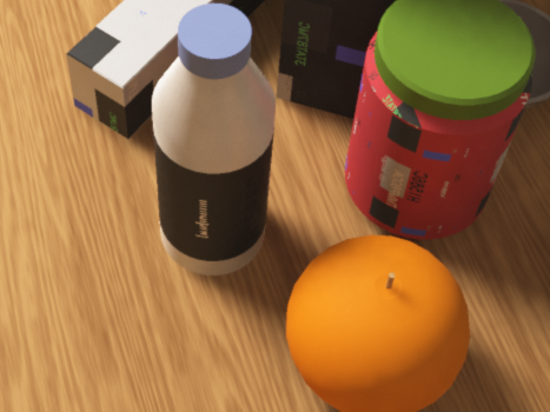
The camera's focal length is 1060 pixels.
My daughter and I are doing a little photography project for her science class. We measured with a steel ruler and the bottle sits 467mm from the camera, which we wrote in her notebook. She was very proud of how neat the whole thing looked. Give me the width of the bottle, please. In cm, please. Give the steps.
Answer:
Distance = 46.7 cm (from the question)
Opposite edges: (154, 139), (272, 139)
Apparent size = 272 − 154 = 118 px
Real size = distance × apparent size ÷ focal length = 46.7 × 118 ÷ 1060 = 5.2 cm
